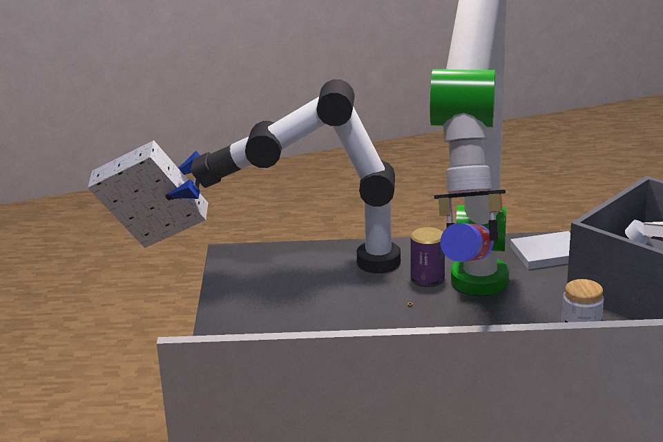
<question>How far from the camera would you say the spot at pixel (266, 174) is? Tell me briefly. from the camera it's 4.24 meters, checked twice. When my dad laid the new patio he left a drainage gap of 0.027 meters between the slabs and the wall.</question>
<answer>The distance between the lens and the spot at pixel (266, 174) is 4.24 meters.</answer>
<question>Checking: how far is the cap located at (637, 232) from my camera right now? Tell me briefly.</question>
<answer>The cap located at (637, 232) has a depth from the camera of 2.14 meters.</answer>
